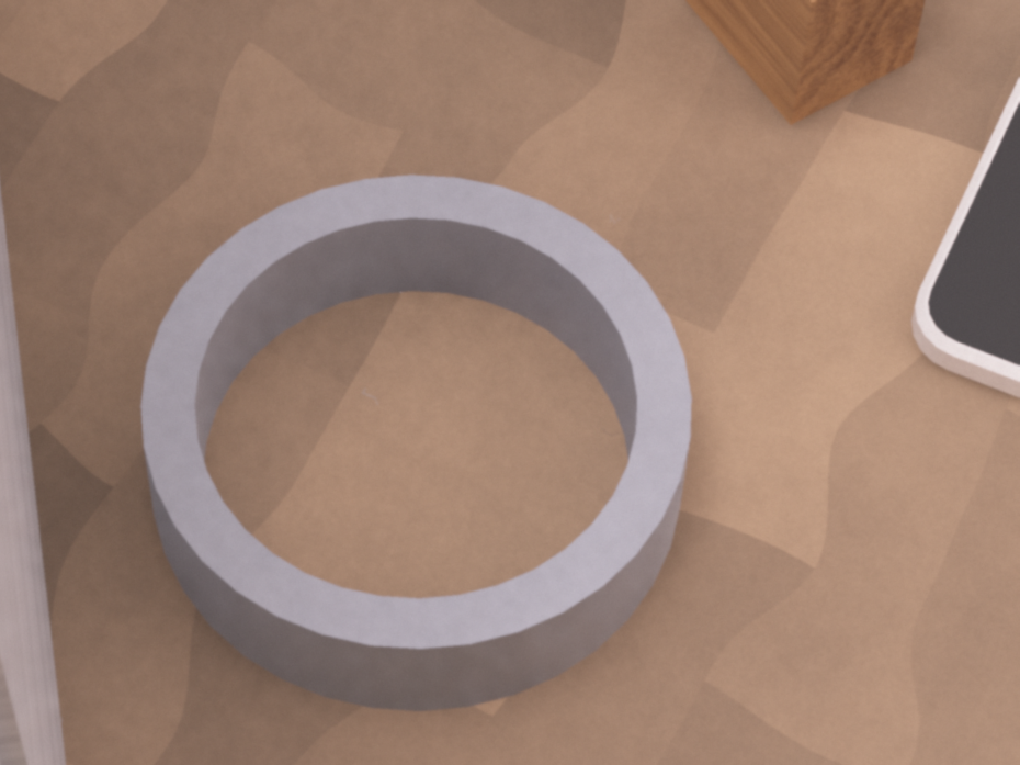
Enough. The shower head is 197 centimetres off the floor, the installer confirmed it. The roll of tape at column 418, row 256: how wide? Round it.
9 centimetres

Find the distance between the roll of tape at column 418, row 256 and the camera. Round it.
58 centimetres

